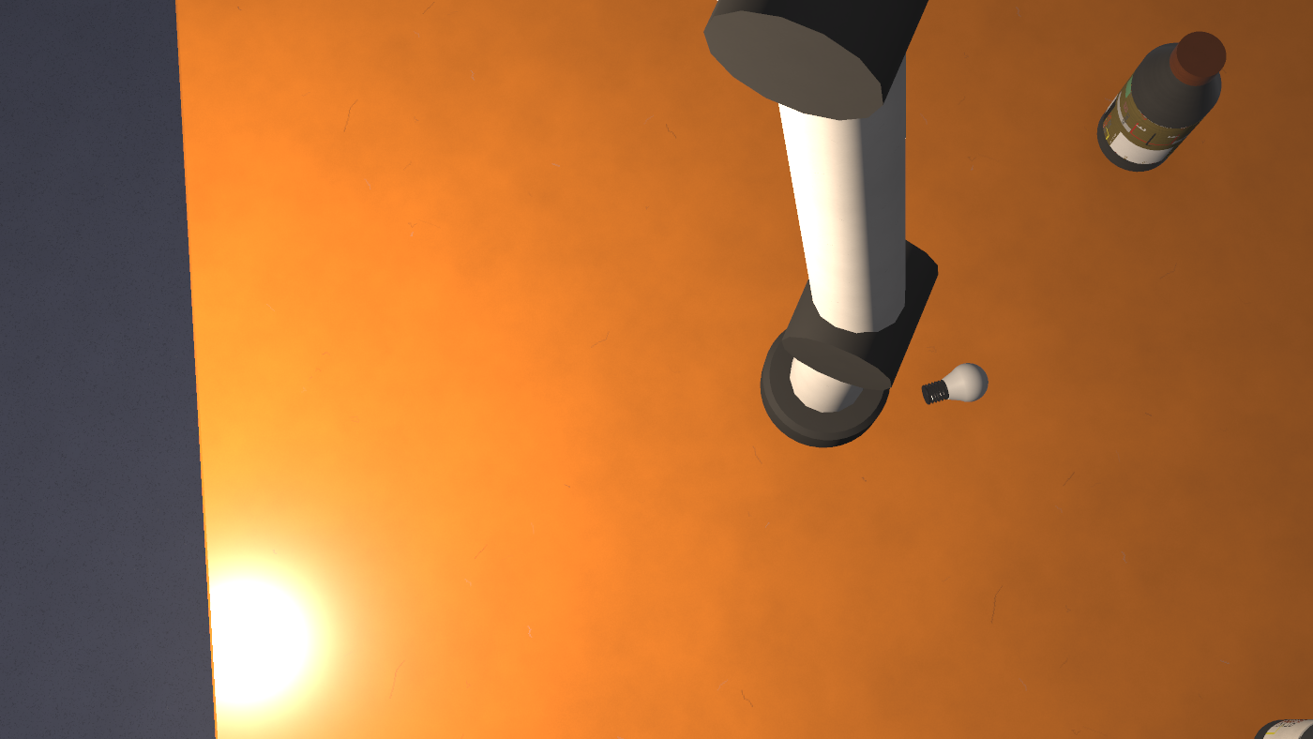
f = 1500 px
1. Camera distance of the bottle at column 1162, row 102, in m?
0.933 m.
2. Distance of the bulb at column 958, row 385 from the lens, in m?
0.97 m.
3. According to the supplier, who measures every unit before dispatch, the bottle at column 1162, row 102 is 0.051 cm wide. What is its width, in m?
I think there's been a mix-up: it looks like 0.051 m, not 0.051 cm.
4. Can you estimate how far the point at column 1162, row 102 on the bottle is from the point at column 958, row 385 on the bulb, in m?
0.217 m.
